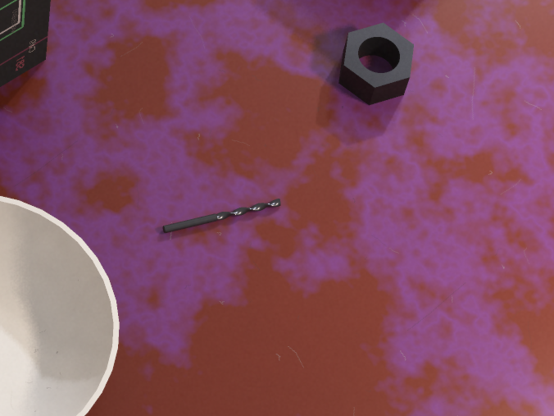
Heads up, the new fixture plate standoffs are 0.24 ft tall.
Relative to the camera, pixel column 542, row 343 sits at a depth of 4.3 ft.
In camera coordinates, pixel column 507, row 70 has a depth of 4.6 ft.
